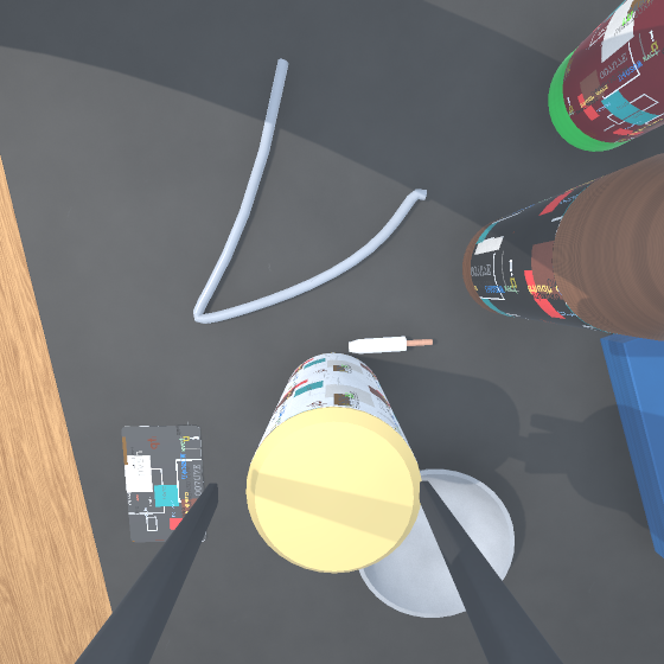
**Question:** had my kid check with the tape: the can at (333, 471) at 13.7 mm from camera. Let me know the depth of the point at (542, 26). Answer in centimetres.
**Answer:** 23.1 cm

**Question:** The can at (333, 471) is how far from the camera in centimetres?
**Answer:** About 13.7 cm, going by the photo. Is 13.7 mm a typo?

